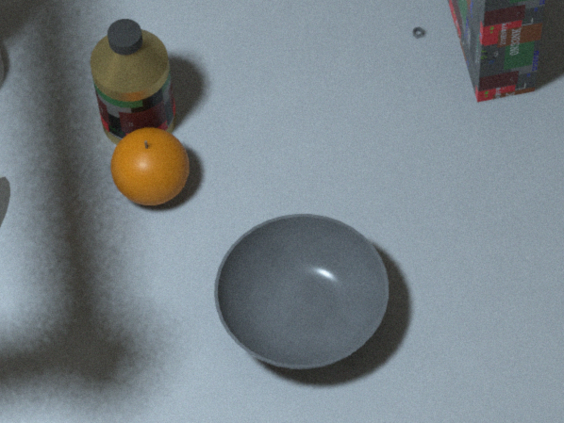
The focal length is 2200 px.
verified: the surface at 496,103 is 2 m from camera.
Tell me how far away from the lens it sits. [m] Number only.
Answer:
2
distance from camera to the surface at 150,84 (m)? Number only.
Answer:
1.91
